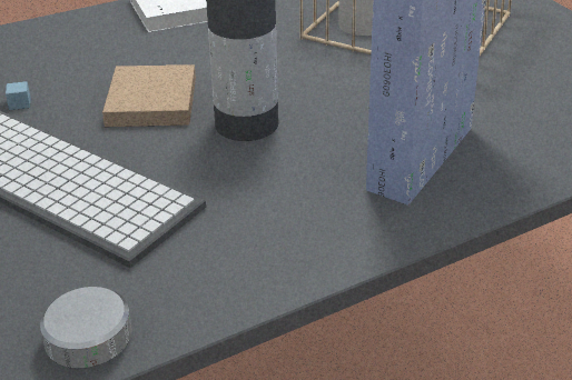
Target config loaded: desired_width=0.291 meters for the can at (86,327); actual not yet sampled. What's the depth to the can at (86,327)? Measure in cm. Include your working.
True span ≈ 8.1 cm
Edge pixels: (43, 336), (129, 319)
Apparent span = √((129 − 43)² + (336 − 319)²) = 88 px
Focal length ≈ 900 px
Depth = focal length × true span ÷ apparent span = 900 × 8.1 ÷ 88 = 82.8 cm
